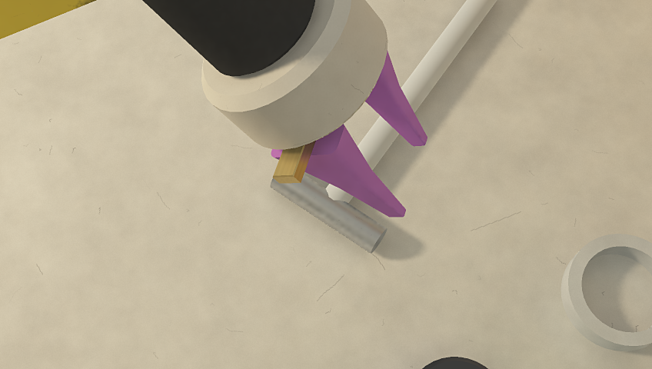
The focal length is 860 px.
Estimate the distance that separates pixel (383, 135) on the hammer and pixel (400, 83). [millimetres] 75 mm
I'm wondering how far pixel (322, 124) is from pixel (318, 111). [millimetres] 8 mm
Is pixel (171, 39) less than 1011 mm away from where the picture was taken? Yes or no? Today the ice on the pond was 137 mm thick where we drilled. Yes
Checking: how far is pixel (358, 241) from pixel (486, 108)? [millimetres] 189 mm
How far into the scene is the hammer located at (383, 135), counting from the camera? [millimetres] 789 mm
